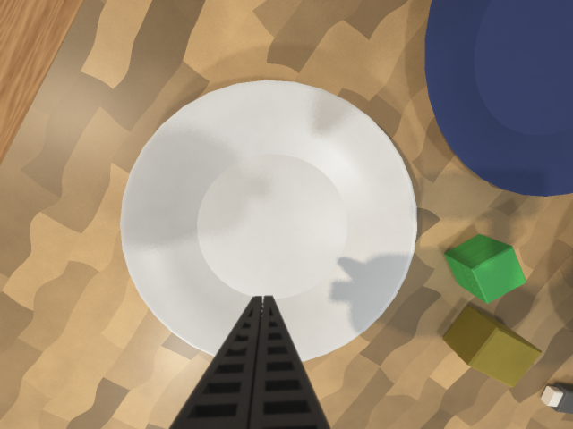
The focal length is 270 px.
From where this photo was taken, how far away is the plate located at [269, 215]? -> 19.1 cm
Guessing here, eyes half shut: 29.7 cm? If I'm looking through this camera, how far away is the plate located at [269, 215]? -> 19.1 cm
